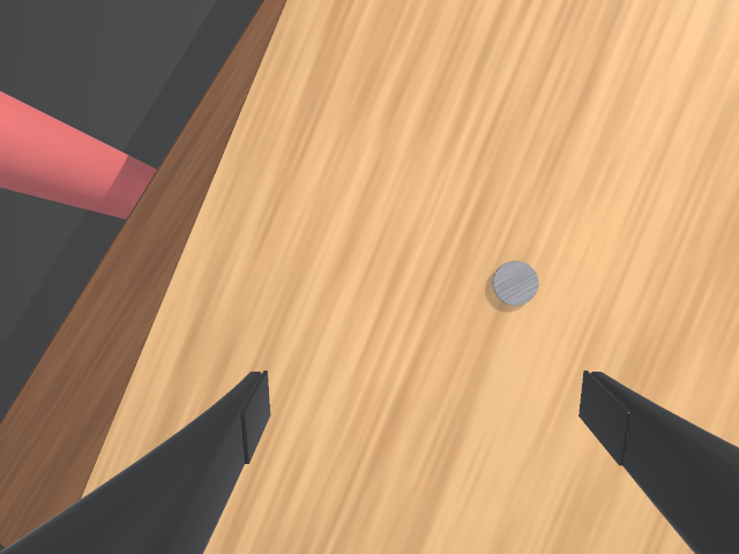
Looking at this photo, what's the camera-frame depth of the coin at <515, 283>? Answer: Estimated at 0.18 m.
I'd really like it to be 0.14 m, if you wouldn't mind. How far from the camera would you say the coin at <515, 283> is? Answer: That's 0.18 m.
